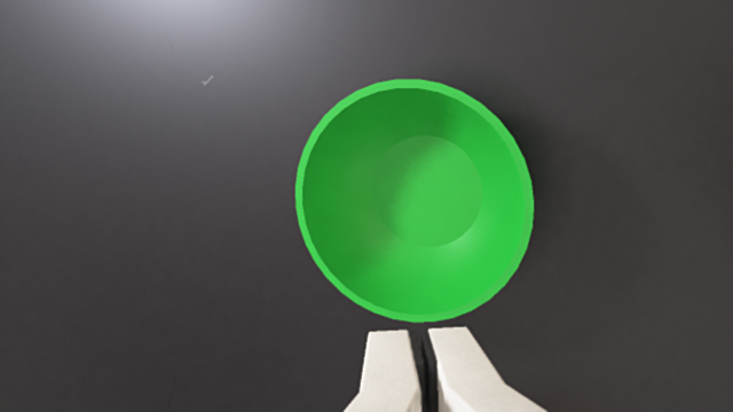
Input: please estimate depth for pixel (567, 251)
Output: Around 22 centimetres.
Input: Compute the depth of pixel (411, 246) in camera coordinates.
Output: 23.8 centimetres, roughly.
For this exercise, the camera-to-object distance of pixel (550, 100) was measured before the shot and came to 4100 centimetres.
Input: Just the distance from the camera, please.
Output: 4100 centimetres can't be right. It looks like about 21.1 centimetres.
